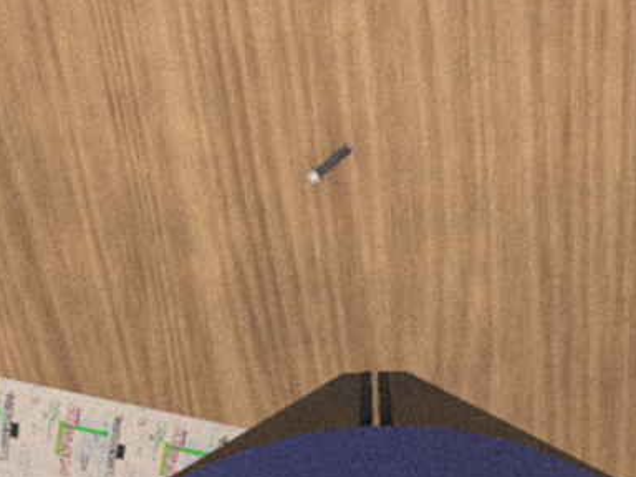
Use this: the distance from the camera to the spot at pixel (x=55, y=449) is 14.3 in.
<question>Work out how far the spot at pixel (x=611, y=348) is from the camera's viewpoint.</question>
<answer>Roughly 13.1 in</answer>
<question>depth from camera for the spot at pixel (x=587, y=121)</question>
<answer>Roughly 12 in</answer>
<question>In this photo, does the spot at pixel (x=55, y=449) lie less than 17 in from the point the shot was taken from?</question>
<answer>Yep</answer>
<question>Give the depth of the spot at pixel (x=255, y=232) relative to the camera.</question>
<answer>Roughly 12.9 in</answer>
